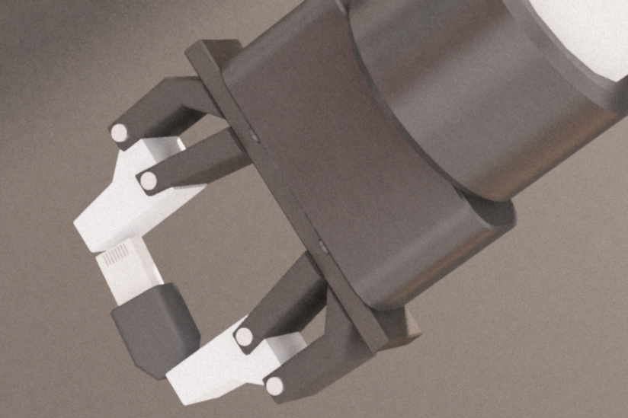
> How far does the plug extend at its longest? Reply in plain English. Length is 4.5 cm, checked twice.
The true length of the plug, not its pixel size, is 4.5 cm.
